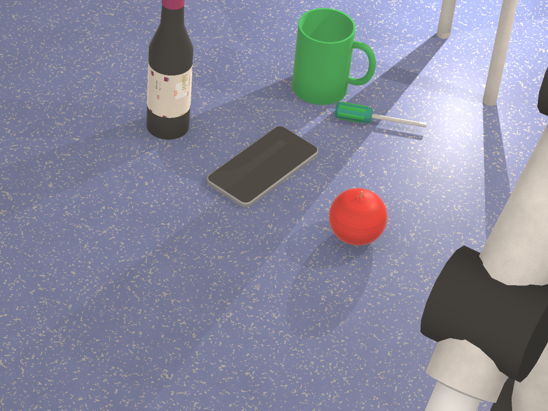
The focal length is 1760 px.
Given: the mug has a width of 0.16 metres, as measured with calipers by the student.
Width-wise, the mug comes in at 0.16 metres.
